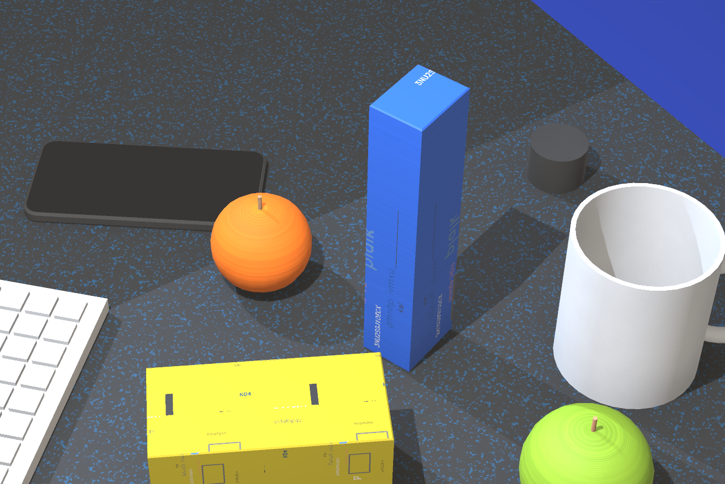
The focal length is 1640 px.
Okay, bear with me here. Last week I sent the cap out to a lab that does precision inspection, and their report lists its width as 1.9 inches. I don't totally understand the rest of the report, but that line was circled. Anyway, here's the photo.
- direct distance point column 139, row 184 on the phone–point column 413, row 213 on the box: 13.1 inches.
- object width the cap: 1.9 inches.
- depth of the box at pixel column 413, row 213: 44.7 inches.
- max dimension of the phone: 7.7 inches.
